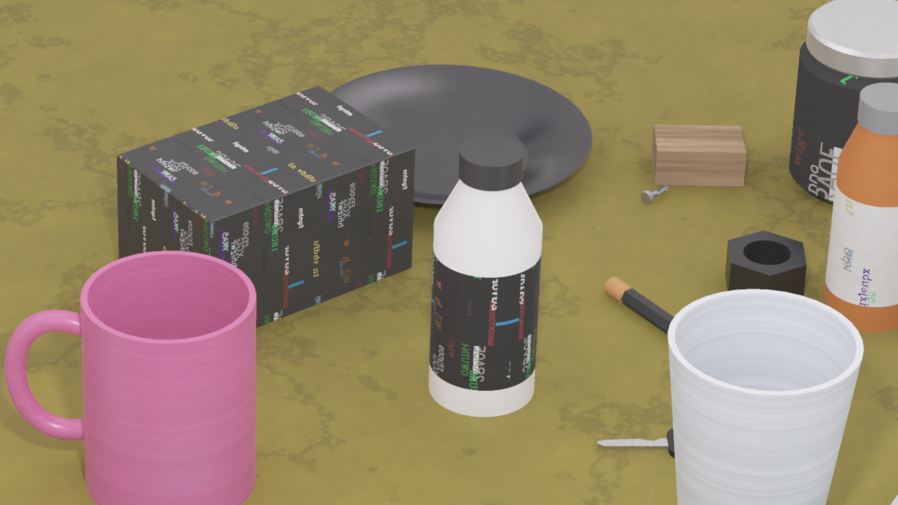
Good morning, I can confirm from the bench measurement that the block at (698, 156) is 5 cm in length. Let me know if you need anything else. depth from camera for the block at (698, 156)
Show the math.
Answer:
Real size ≈ 5.0 cm, as given
Edges: (651, 154), (745, 156)
Size in the image = √((745 − 651)² + (156 − 154)²) = 94 px
Focal length ≈ 3450 px
Distance from the camera = focal length × real size ÷ size in the image = 3450 × 5.0 ÷ 94 = 183.5 cm
